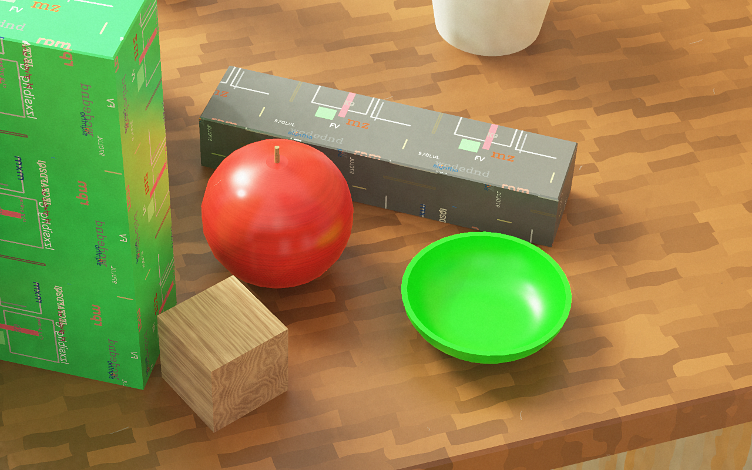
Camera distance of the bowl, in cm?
95.5

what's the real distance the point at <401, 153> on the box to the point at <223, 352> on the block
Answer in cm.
18

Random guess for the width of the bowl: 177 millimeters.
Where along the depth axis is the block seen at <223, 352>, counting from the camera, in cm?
86.4

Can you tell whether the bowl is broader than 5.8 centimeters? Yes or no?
yes

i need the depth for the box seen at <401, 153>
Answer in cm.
98.4

